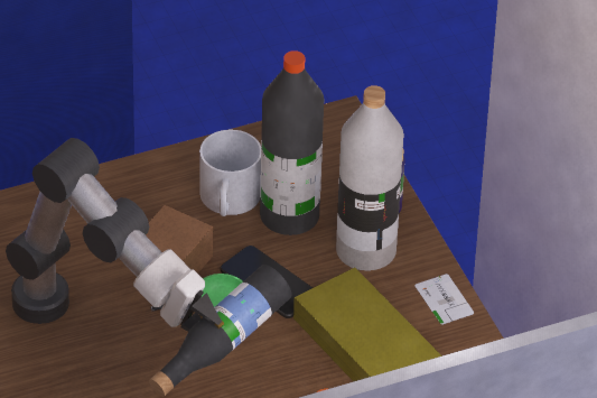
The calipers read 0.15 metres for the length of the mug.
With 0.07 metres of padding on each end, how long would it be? 0.29 metres.
